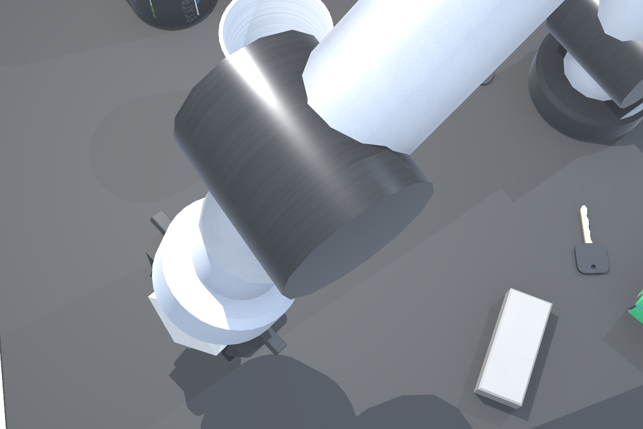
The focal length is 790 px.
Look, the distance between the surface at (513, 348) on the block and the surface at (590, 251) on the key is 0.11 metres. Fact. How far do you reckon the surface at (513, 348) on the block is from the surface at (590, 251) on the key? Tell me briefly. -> 0.11 metres
